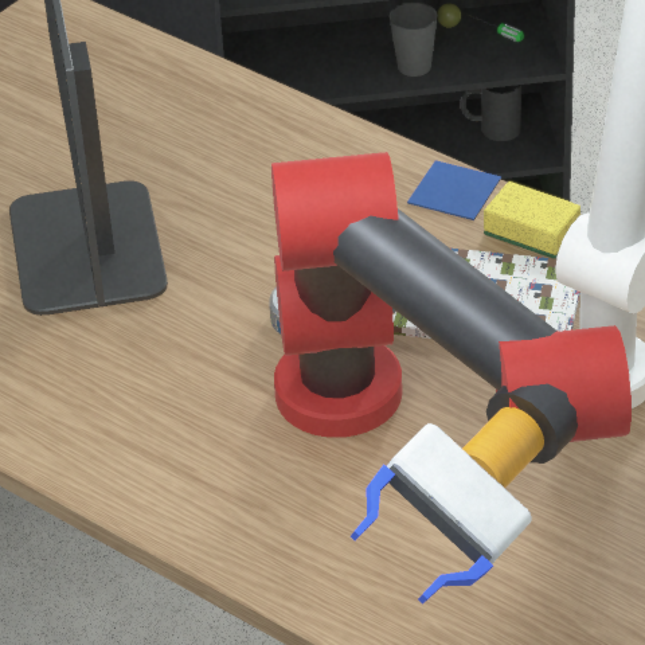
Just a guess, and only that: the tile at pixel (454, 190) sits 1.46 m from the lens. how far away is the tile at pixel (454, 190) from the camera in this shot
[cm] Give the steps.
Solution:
Physical size ≈ 8.7 cm
Edges: (420, 181), (487, 198)
Size in pixels = √((487 - 420)² + (198 - 181)²) = 69 px
Focal length ≈ 2580 px
Depth = focal length × physical size / size in pixels = 2580 × 8.7 / 69 = 325.3 cm
